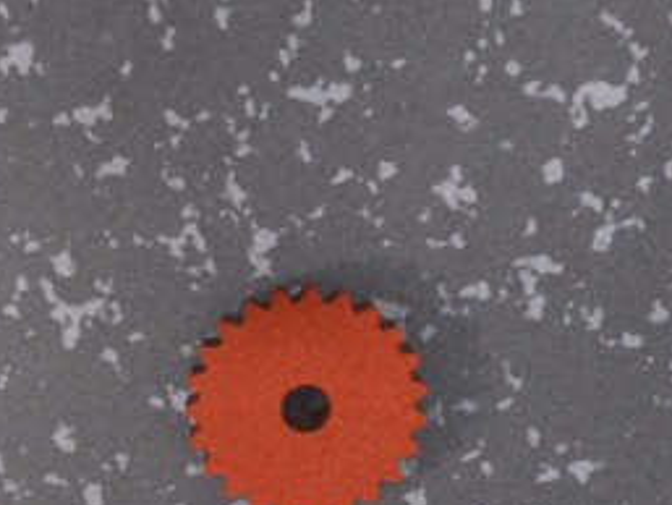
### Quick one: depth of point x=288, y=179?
About 10.2 in.

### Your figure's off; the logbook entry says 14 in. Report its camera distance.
Depth: 14 in.

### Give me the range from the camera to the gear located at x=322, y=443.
13.8 in.

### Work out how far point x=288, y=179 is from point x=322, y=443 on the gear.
I get 3.4 in.

